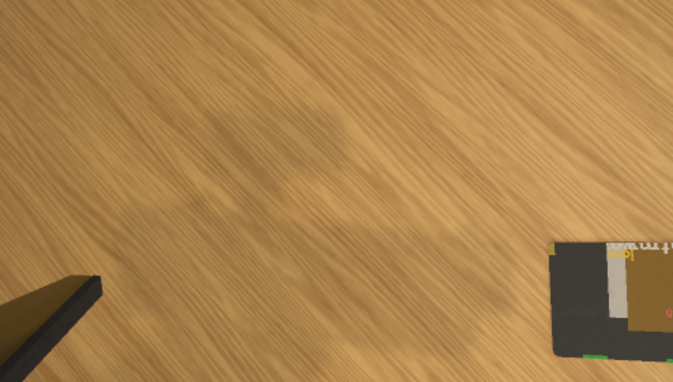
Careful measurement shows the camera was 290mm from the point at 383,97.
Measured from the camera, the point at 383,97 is 290mm away.
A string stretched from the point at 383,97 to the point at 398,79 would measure 12mm.
